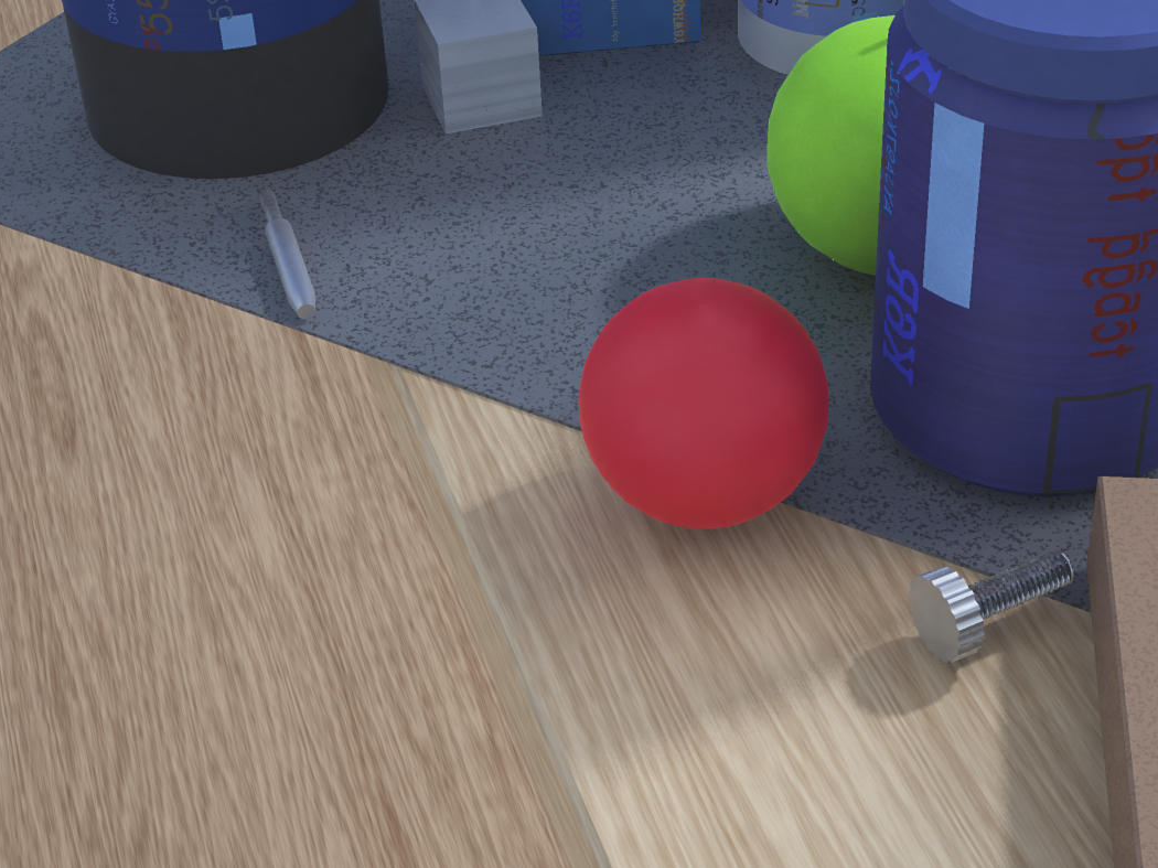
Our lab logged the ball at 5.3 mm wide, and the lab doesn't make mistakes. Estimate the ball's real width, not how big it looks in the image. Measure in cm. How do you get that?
5.3 mm can't be right, so I'll go by the picture.
Depth ≈ 48.0 cm
Opposite edges: (579, 403), (827, 403)
Size in pixels = 827 - 579 = 248 px
Focal length ≈ 2230 px
Physical size = depth * size in pixels / focal length = 48.0 * 248 / 2230 = 5.3 cm
